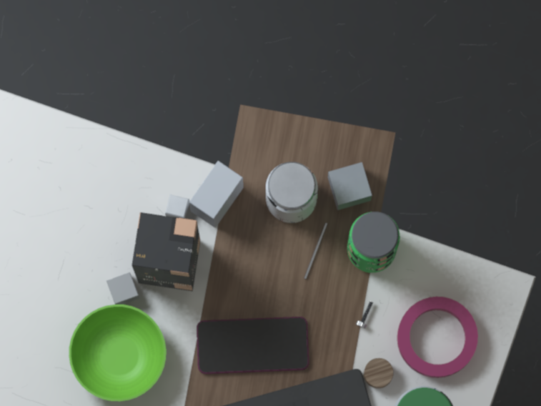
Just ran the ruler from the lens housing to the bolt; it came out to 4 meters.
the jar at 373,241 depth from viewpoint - 3.9 meters
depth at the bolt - 4 meters
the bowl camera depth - 4 meters
